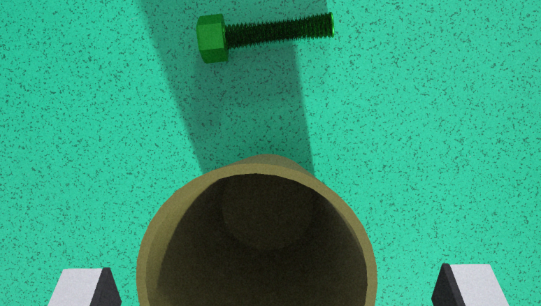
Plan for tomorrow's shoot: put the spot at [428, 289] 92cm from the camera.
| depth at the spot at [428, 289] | 24.2cm |
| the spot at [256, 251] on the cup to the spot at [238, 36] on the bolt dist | 10.4cm |
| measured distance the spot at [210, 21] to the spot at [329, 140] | 8cm |
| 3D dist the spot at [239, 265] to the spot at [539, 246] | 15cm |
